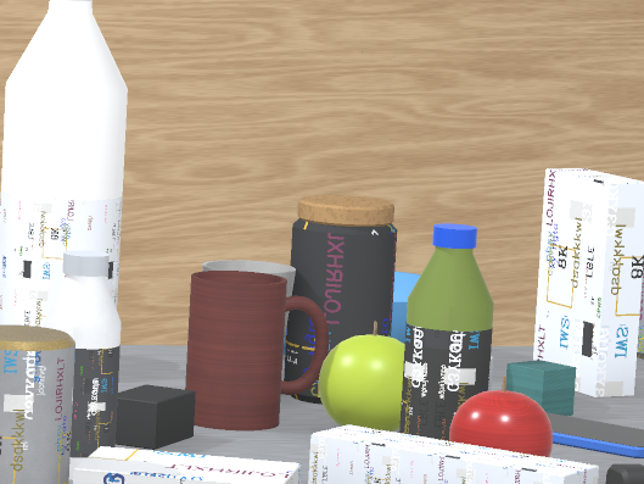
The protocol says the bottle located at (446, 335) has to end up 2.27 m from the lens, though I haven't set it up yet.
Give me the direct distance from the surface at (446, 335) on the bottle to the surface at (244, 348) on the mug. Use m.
0.19 m
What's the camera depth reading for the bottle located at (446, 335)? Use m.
2.54 m
